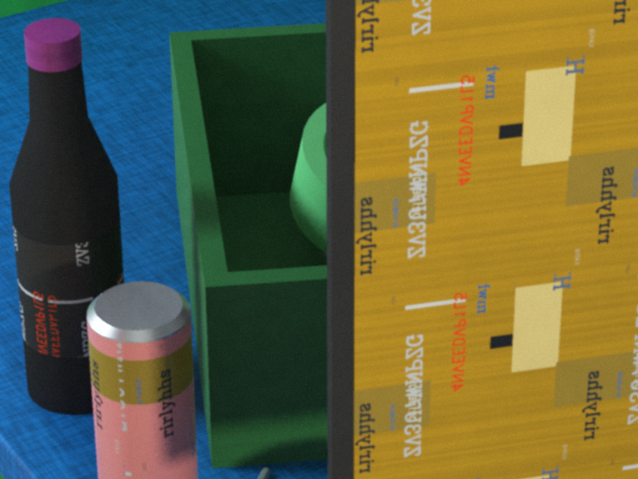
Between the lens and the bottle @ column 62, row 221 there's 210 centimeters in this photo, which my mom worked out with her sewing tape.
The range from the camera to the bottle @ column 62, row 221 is 210 centimeters.
